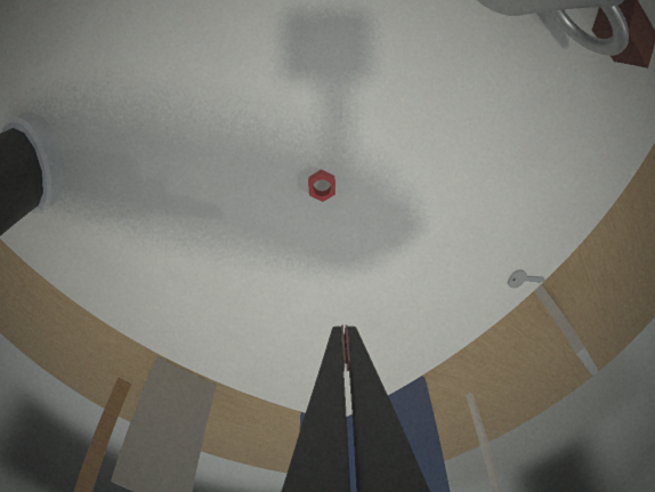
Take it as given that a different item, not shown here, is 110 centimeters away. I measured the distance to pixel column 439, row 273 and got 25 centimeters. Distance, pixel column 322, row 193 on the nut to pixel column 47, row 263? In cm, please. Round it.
36
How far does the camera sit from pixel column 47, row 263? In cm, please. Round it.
24
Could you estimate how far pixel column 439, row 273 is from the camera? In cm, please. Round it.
25
